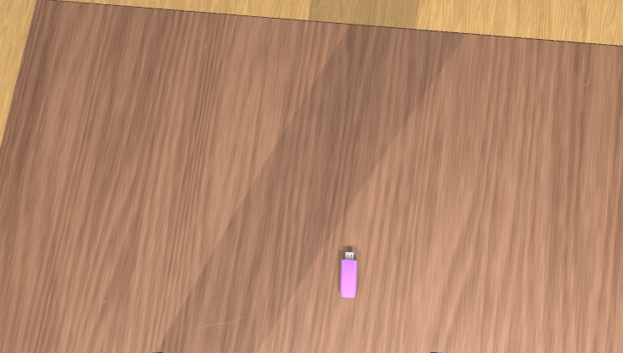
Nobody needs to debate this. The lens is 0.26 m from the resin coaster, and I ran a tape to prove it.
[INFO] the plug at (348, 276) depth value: 0.44 m.
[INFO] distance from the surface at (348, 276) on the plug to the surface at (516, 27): 1.22 m.
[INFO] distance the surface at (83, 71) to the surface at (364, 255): 0.37 m.
